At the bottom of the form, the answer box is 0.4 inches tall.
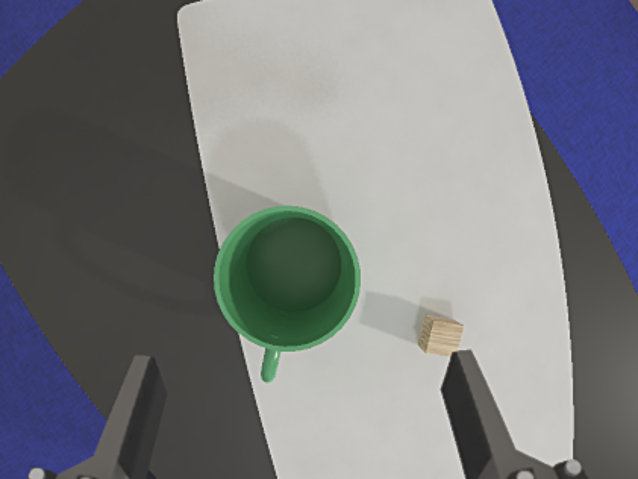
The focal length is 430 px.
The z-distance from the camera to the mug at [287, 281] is 14 inches.
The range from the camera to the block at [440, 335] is 13 inches.
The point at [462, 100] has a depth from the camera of 14 inches.
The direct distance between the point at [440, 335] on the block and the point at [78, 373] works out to 13 inches.
